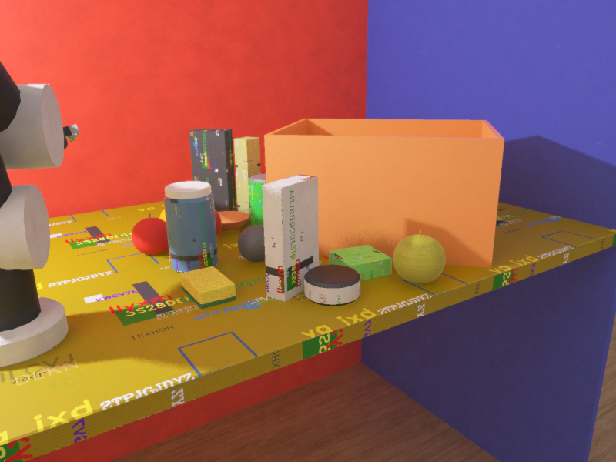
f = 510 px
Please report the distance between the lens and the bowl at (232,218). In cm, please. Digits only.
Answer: 116.1
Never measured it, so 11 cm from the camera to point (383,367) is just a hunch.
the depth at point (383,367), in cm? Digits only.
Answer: 184.4
